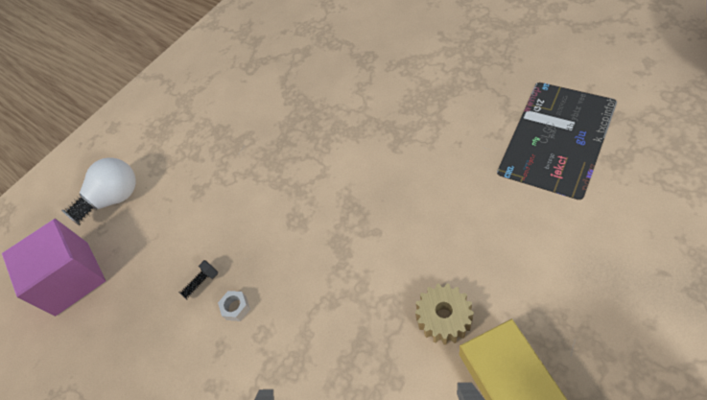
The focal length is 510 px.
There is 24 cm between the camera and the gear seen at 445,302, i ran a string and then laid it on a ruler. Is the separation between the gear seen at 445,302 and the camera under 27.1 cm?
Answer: Yes
